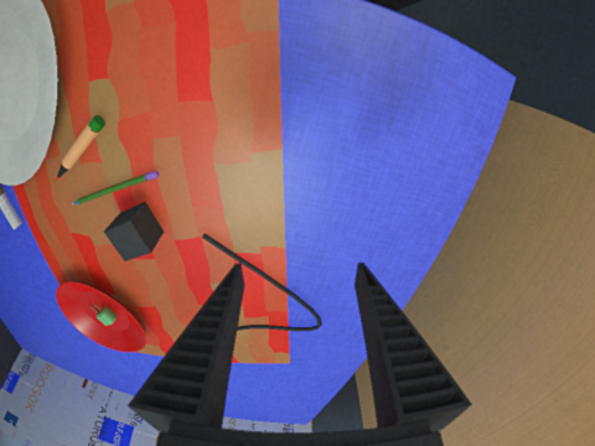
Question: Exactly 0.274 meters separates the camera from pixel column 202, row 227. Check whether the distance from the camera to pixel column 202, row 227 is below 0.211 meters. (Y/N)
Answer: N.

